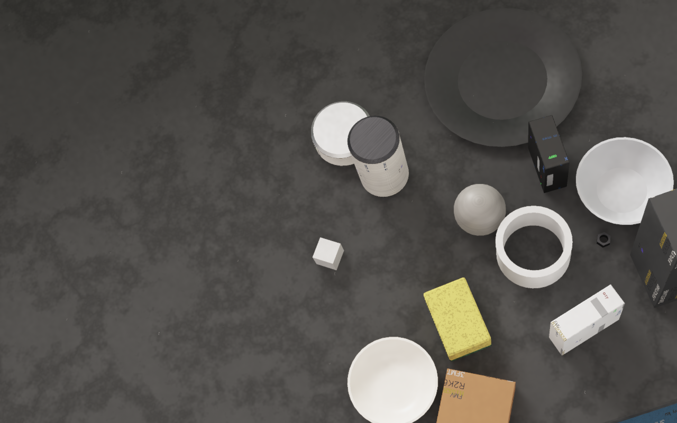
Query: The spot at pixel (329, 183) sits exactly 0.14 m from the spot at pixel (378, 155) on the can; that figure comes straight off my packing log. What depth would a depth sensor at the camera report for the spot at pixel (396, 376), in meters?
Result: 1.2 m.
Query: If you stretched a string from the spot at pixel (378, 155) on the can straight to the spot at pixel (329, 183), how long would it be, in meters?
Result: 0.14 m.
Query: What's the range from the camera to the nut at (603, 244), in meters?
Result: 1.21 m.
